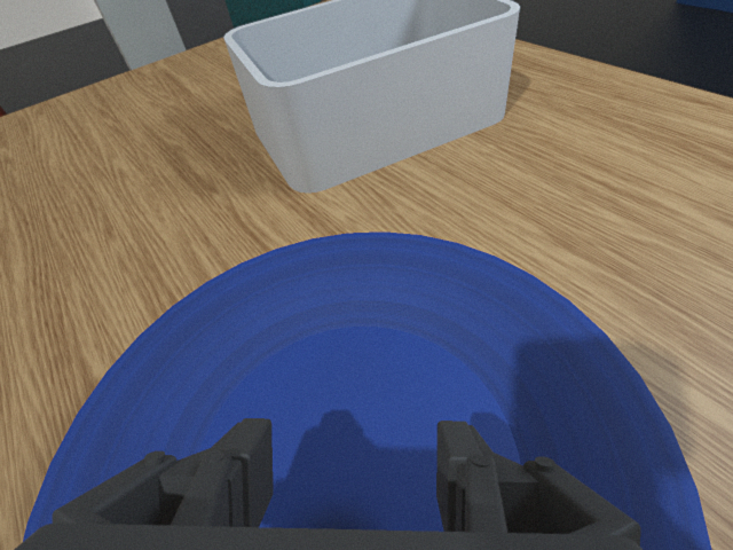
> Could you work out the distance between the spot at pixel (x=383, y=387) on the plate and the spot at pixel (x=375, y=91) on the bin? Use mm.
182
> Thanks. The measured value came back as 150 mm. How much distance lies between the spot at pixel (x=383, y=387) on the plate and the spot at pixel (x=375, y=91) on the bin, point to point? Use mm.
150
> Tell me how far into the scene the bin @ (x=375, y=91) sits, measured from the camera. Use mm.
215
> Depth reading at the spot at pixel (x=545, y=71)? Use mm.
307
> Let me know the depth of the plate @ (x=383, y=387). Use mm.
152
